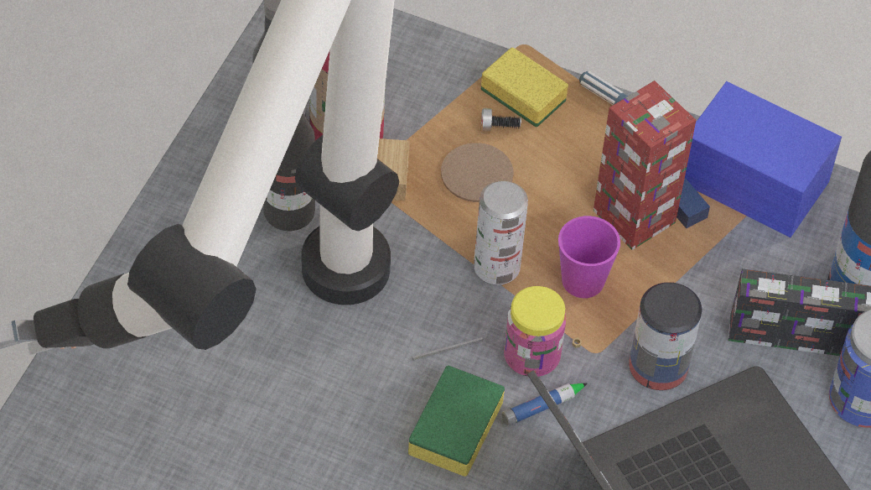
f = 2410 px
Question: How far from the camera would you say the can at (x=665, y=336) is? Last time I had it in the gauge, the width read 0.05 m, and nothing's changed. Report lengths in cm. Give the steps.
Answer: True span = 5.0 cm, as given
Edges: (634, 330), (694, 342)
Apparent span = sqrt((694 - 634)**2 + (342 - 330)**2) = 61 px
Distance = focal length * true span / apparent span = 2410 * 5.0 / 61 = 197.5 cm
